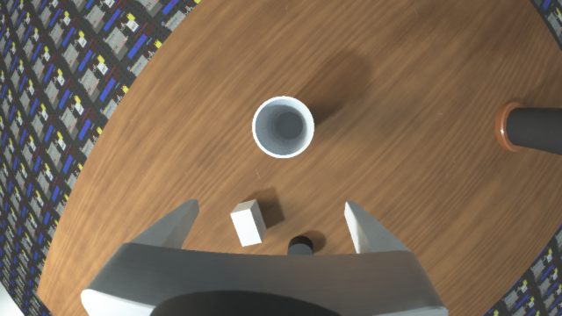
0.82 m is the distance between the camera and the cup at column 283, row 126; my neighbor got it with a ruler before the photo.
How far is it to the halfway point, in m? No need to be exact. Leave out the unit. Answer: 0.41
